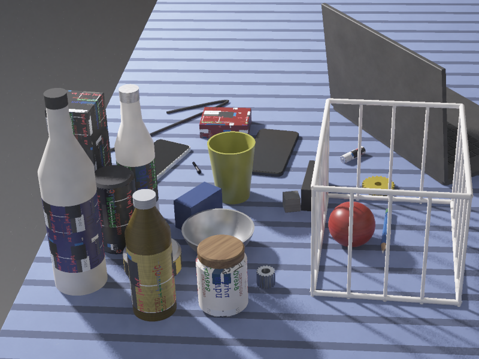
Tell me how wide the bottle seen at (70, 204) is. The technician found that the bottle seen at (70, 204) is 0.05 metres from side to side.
I'll go with the given 0.05 metres.

